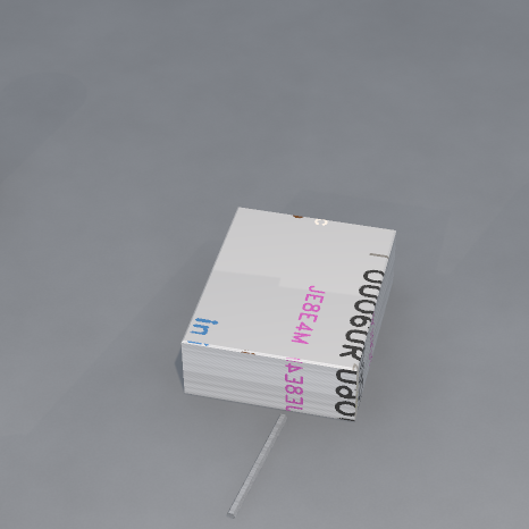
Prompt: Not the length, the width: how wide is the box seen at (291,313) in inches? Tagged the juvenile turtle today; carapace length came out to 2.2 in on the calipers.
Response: 2.9 in

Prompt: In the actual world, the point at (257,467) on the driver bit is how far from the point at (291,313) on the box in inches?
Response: 2.5 in

